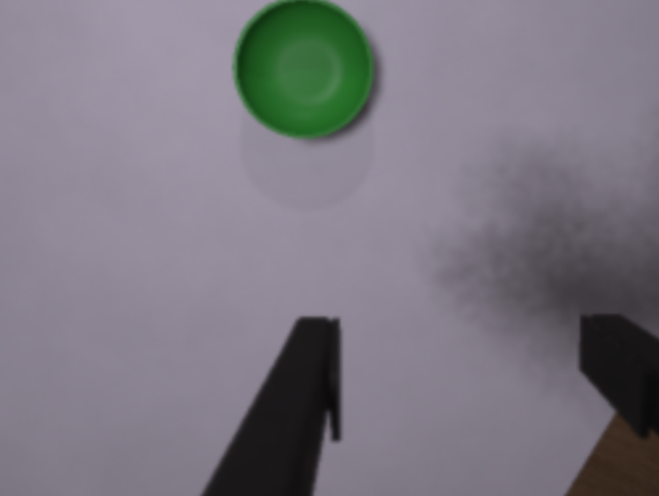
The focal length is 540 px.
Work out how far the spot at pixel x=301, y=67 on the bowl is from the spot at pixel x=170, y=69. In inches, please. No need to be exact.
about 4 in

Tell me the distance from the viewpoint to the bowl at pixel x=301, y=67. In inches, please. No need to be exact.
about 15 in

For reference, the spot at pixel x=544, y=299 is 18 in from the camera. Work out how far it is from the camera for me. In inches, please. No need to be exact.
18 in

